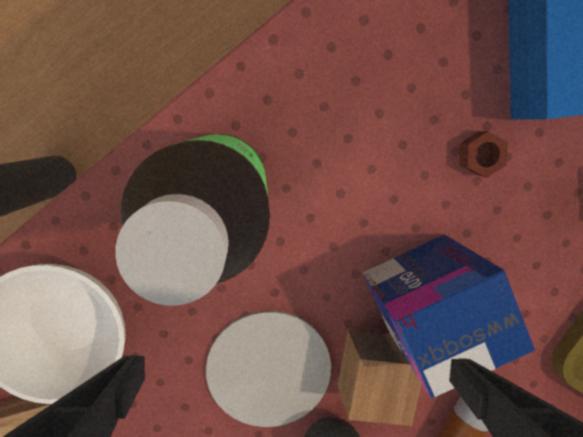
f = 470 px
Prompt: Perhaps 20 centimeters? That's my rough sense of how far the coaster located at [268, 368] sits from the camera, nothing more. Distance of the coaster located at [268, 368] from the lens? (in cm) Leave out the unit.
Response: 33.1

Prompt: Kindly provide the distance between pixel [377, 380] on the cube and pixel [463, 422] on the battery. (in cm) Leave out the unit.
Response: 8.5

